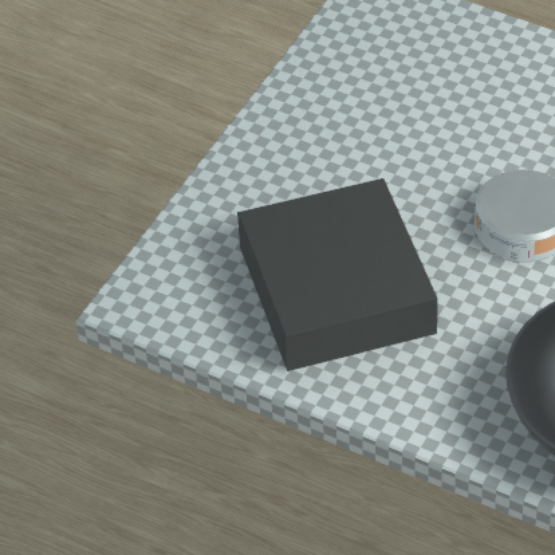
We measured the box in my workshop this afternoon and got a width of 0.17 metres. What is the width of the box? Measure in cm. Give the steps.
True span = 17.0 cm, as given
Answer: 17.0 cm
